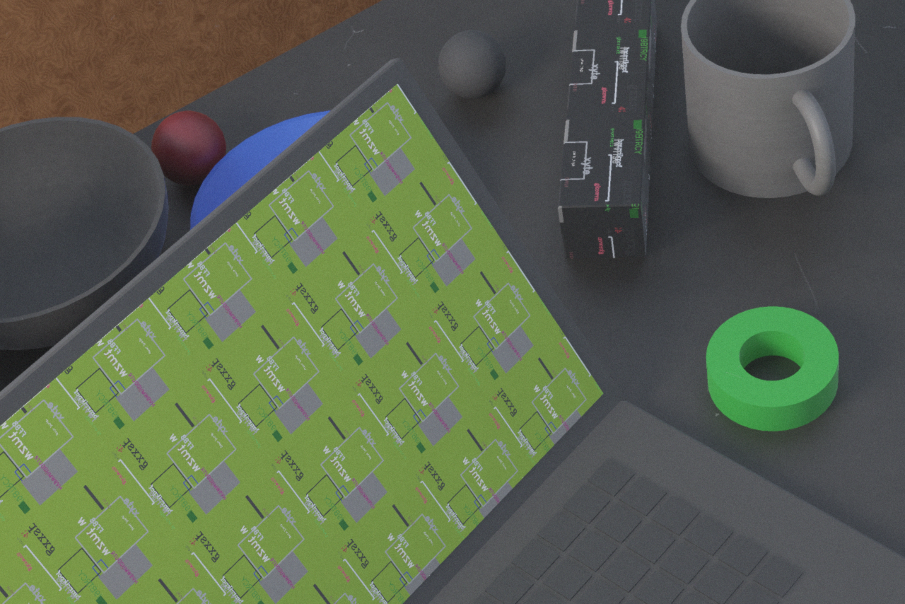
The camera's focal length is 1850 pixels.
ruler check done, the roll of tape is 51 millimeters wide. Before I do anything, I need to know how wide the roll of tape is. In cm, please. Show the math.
Physical size = 5.1 cm, as given
Answer: 5.1 cm
